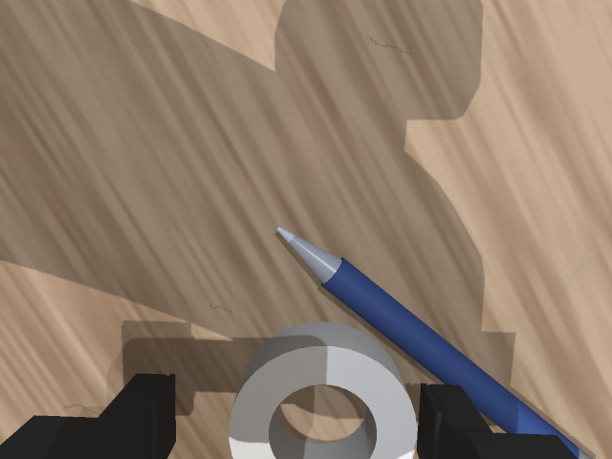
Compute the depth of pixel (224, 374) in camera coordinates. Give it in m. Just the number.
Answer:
0.152
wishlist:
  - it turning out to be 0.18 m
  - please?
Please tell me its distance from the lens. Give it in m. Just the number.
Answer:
0.152
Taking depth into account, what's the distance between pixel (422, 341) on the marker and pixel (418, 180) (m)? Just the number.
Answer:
0.049
